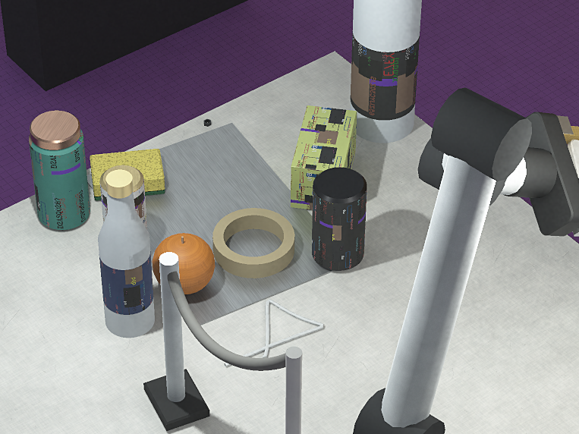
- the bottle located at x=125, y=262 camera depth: 219 centimetres
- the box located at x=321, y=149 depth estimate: 241 centimetres
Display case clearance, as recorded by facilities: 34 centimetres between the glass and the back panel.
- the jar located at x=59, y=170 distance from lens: 233 centimetres
